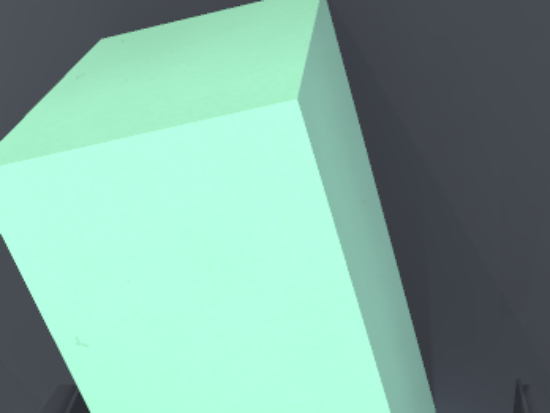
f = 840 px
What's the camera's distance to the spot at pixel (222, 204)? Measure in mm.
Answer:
Approx. 87 millimeters.
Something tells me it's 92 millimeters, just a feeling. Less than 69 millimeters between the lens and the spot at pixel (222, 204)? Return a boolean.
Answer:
False
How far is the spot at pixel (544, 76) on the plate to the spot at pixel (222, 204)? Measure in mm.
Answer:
Approx. 61 millimeters.
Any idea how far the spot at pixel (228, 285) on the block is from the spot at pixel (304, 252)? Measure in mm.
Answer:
Approx. 9 millimeters.
